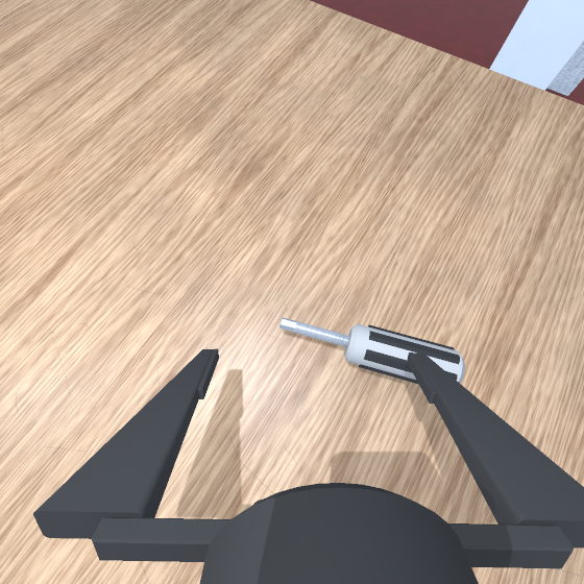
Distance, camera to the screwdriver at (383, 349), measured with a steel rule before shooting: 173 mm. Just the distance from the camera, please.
173 mm
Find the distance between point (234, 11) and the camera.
319 mm
